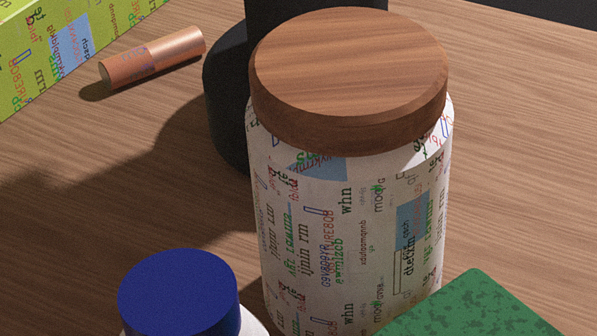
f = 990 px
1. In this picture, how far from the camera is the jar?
The z-distance from the camera to the jar is 28.2 cm.
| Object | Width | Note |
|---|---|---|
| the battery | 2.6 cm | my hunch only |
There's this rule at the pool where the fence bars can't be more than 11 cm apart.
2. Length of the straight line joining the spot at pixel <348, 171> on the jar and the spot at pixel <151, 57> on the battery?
The vector from the spot at pixel <348, 171> on the jar to the spot at pixel <151, 57> on the battery has a length of 20.6 cm.
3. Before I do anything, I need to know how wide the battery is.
Measured across, the battery comes to 1.4 cm.
